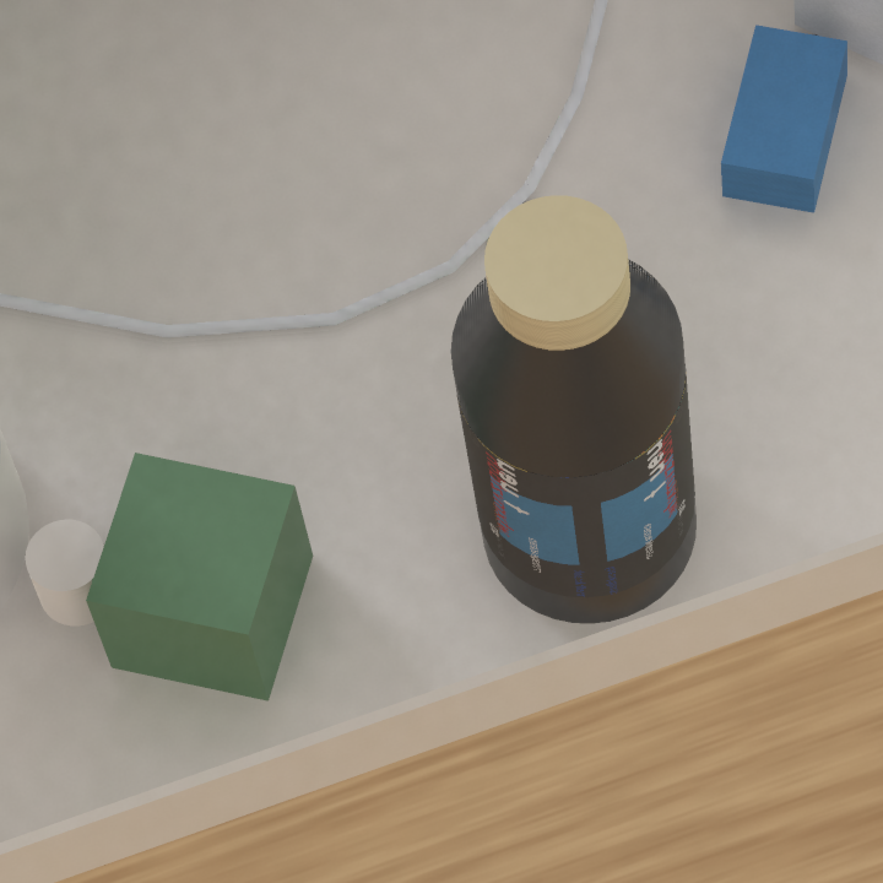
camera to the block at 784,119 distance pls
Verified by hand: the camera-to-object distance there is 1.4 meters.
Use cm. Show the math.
Depth ~ 140.0 cm, as given
Answer: 140.0 cm
